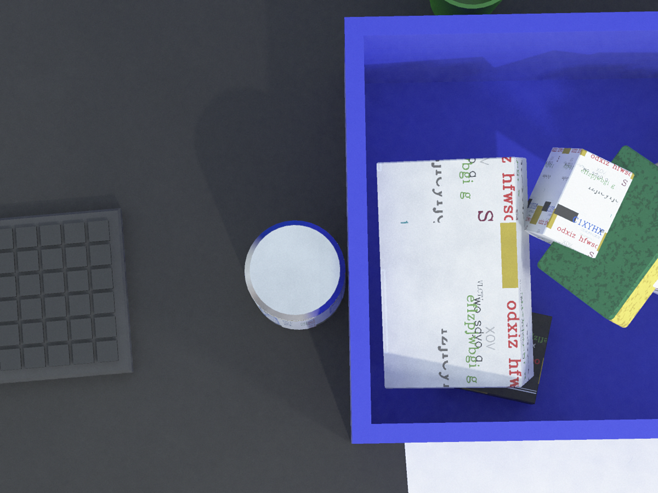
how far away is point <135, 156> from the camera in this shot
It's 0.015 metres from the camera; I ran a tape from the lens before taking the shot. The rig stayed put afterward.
That 0.015 metres doesn't fit this picture. I'd estimate 1.39 metres.
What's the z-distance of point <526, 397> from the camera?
Around 1.34 metres
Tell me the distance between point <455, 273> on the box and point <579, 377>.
Around 0.19 metres
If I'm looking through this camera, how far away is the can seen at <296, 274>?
Around 1.27 metres
